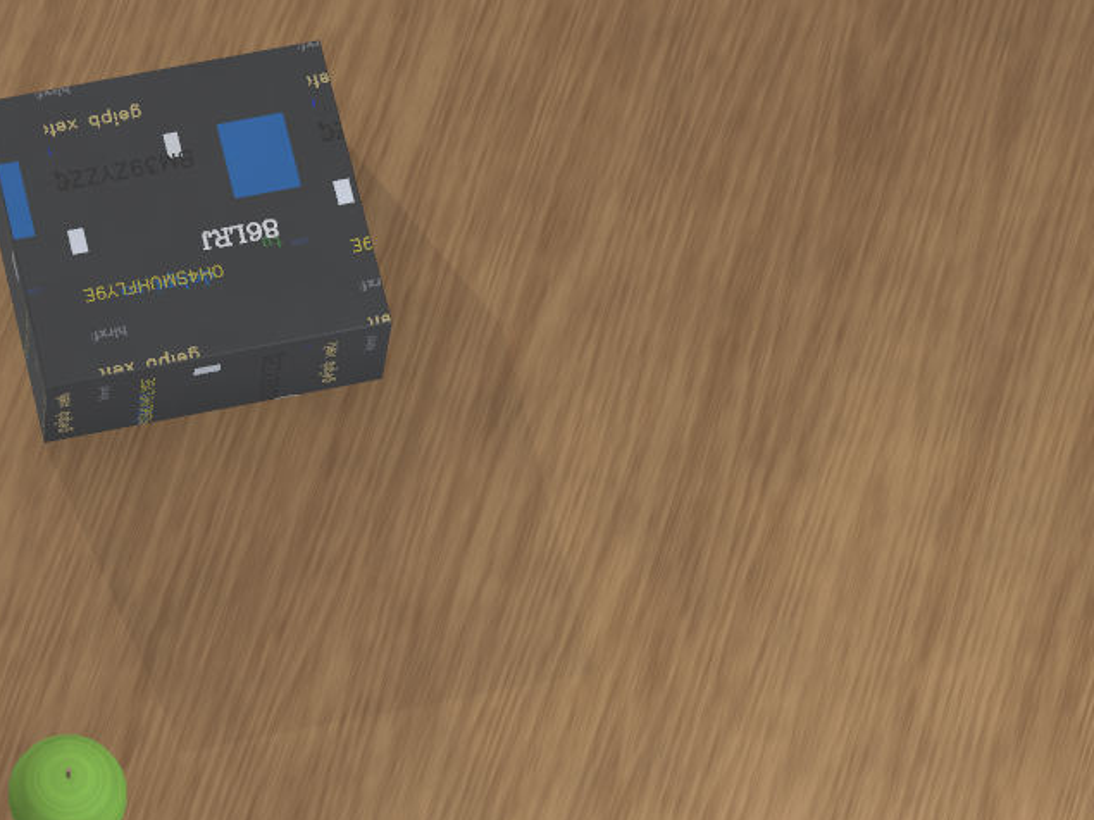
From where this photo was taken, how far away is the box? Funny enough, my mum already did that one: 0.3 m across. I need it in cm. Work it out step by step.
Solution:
Real span ≈ 30.0 cm (given)
Opposite edges: (7, 273), (360, 206)
Apparent span = √((360 − 7)² + (273 − 206)²) = 359 px
Focal length ≈ 5440 px
Depth = focal length × real span ÷ apparent span = 5440 × 30.0 ÷ 359 = 454.6 cm
